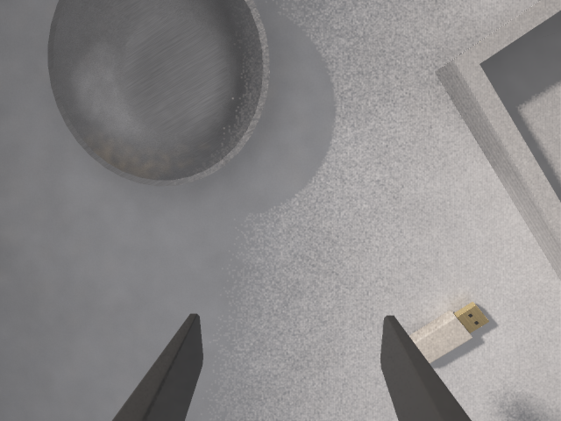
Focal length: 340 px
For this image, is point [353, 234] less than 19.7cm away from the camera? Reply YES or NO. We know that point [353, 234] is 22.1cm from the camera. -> NO.
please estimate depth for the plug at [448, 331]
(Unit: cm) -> 21.5
